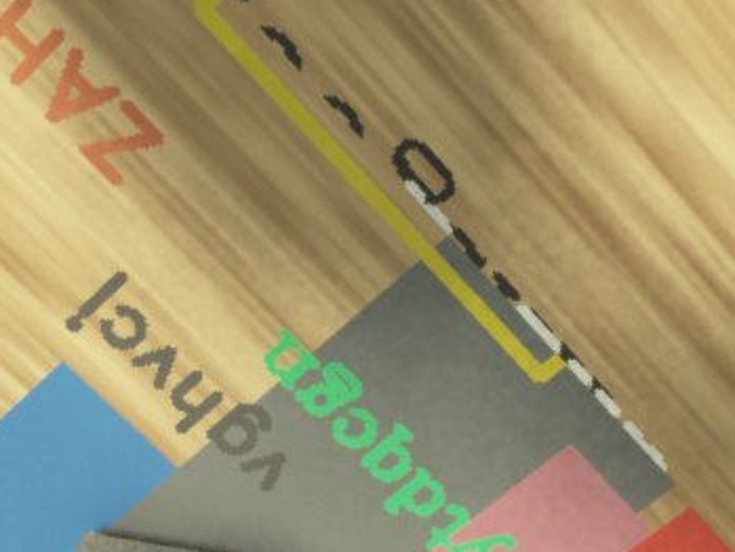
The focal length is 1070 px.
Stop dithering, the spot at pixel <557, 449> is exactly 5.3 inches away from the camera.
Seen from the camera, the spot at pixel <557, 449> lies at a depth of 5.3 inches.
